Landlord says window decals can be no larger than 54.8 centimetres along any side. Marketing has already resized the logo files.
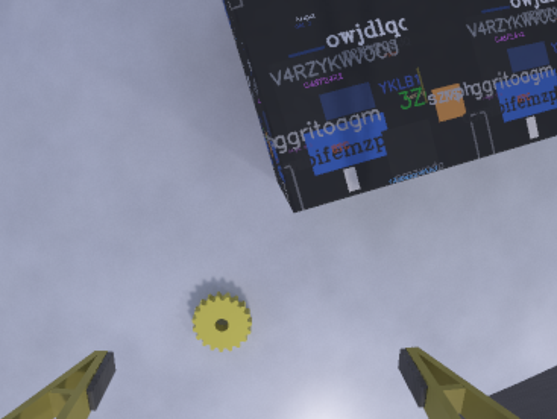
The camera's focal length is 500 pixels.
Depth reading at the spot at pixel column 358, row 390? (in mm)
245 mm
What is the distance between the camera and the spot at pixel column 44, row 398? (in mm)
93 mm
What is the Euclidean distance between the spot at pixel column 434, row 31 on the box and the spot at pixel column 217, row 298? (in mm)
147 mm
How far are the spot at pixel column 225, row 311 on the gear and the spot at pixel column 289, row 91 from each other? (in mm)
121 mm
